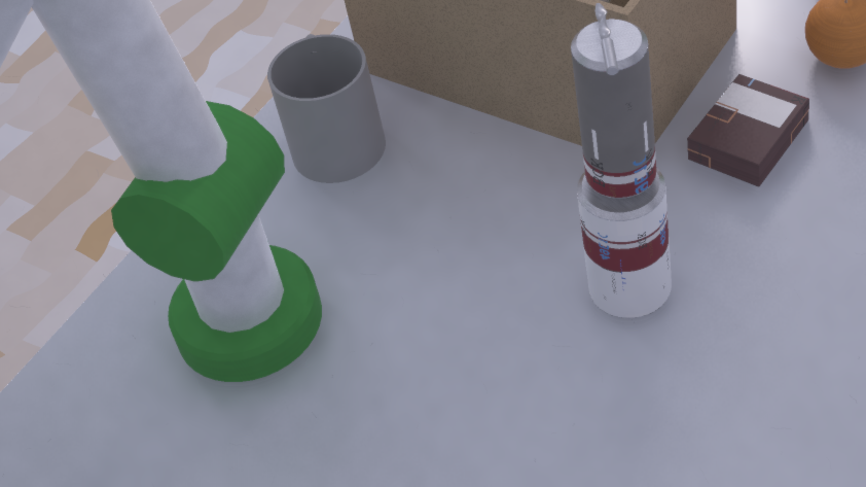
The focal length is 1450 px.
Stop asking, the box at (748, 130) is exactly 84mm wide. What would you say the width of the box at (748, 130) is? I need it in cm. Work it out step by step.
Real span = 8.4 cm (given)
No estimate is needed, so the answer is 8.4 cm.
